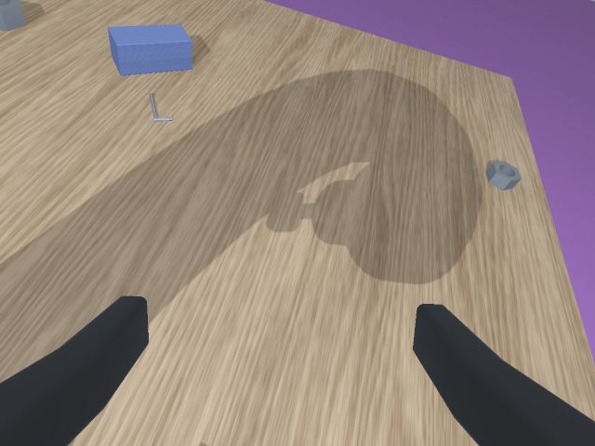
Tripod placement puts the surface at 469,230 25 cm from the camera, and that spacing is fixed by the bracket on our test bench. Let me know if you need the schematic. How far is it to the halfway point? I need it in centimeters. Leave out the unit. 12.5
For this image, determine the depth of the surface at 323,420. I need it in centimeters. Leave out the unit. 15.8
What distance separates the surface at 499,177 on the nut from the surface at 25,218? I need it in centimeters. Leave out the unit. 28.9
